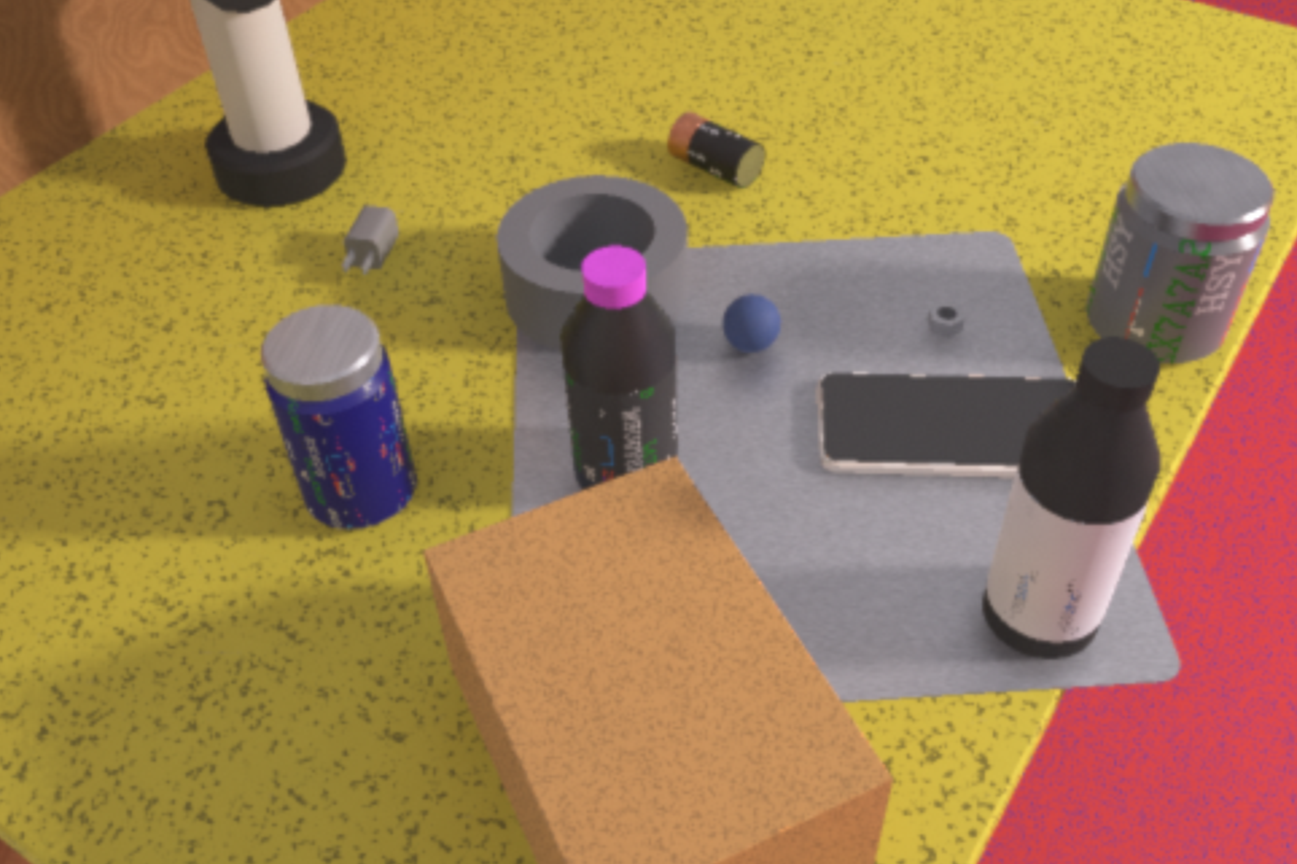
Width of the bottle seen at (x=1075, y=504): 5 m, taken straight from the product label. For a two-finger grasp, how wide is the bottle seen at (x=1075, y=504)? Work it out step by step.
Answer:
5 m can't be right, so I'll go by the picture.
Distance: about 54.9 cm
Edge pixels: (1015, 476), (1140, 518)
Apparent span = sqrt((1140 - 1015)^2 + (518 - 476)^2) = 132 px
Focal length: about 1290 px
Physical span = distance * apparent span / focal length = 54.9 * 132 / 1290 = 5.6 cm
